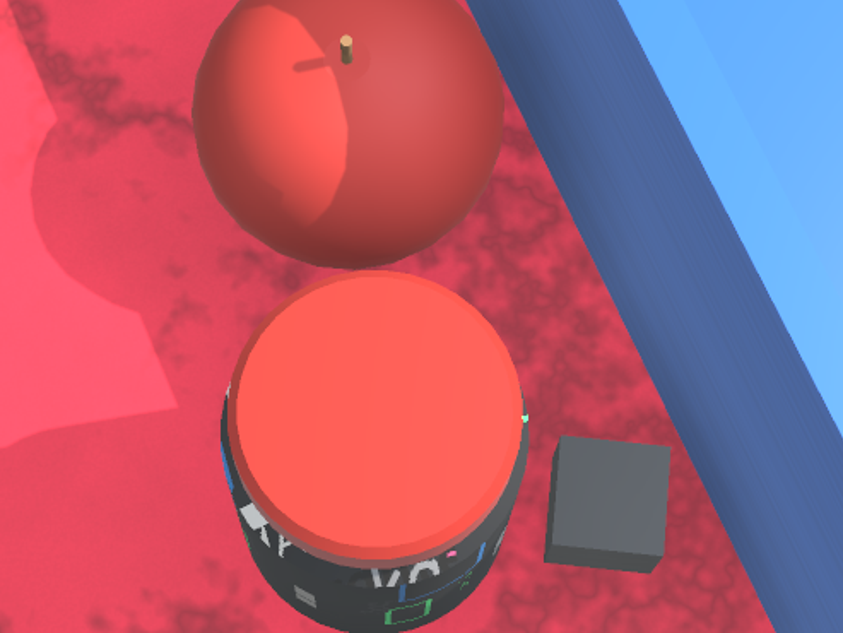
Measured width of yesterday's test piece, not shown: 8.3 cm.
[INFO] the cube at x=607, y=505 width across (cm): 2.5
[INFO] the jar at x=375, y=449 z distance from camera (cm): 41.2
